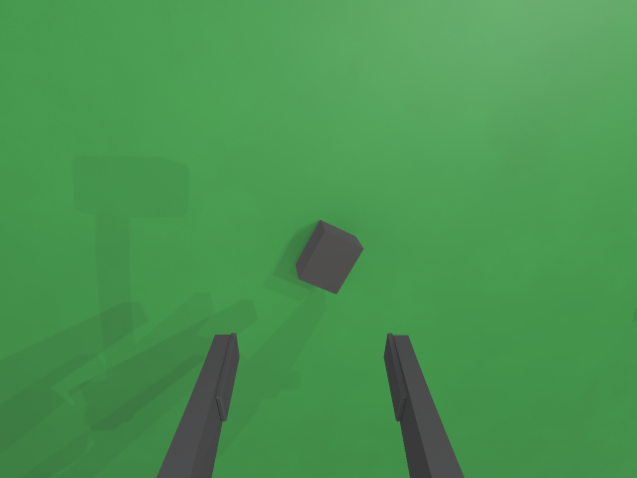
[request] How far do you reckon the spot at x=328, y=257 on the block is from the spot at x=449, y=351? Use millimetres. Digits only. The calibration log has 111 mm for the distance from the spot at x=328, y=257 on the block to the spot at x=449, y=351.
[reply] 111
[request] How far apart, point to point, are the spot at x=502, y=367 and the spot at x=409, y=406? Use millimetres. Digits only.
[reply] 169
